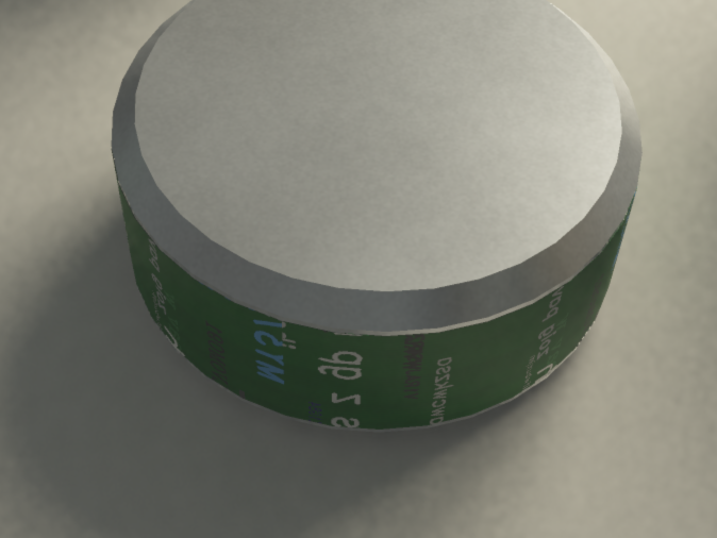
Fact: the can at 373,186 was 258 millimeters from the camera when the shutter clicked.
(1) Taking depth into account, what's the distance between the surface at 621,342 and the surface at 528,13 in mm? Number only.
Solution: 81
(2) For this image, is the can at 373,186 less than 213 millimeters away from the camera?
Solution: Nope.
